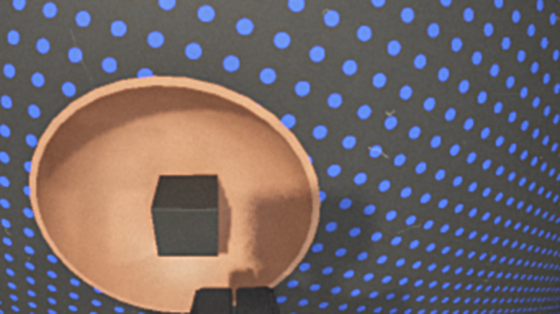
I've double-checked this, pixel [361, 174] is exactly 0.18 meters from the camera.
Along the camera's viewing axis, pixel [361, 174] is 0.18 meters out.
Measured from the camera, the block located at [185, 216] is 0.14 meters away.
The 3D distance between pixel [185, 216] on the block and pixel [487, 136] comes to 0.17 meters.
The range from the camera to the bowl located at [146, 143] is 0.15 meters.
